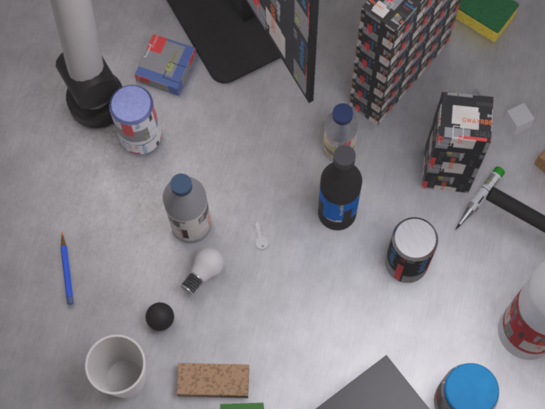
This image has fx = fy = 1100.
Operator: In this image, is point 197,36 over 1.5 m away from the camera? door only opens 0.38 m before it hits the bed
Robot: yes
